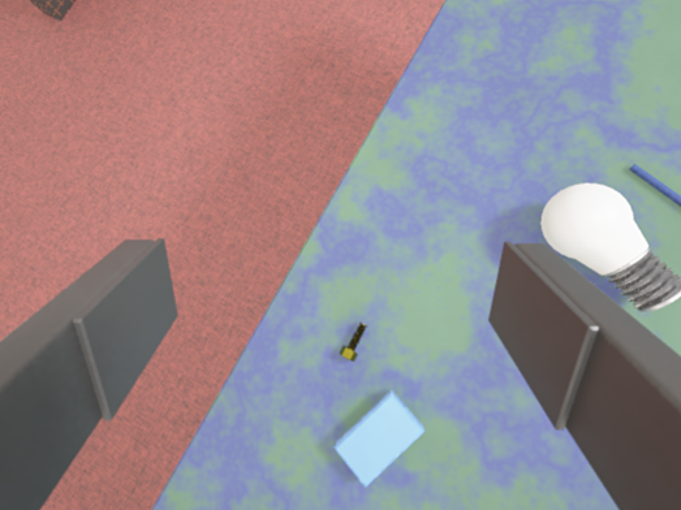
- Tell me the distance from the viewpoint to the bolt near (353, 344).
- 9.5 inches
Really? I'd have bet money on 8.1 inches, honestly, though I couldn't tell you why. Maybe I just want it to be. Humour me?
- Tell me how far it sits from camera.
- 9.5 inches
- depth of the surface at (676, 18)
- 10.1 inches
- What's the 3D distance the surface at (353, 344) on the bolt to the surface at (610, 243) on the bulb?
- 5.9 inches
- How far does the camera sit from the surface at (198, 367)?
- 41.1 inches
